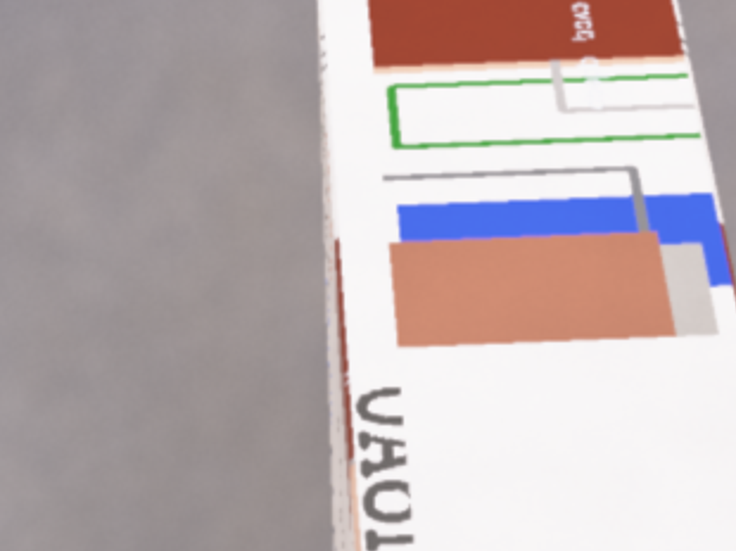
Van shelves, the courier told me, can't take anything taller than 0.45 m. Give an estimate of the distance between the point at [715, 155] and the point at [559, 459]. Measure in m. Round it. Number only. 0.28
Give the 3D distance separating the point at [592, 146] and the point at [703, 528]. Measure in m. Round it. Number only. 0.09
